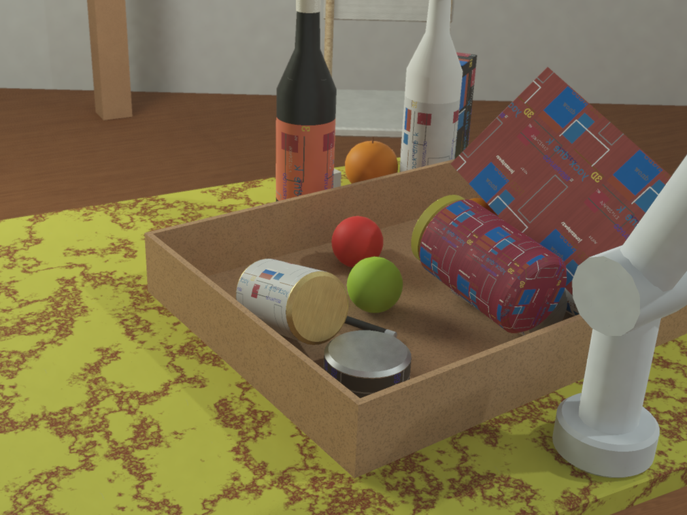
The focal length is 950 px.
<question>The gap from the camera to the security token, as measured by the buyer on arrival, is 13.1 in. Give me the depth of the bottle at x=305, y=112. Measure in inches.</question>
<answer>46.4</answer>
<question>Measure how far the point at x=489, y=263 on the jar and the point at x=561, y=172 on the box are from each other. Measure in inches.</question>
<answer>5.9</answer>
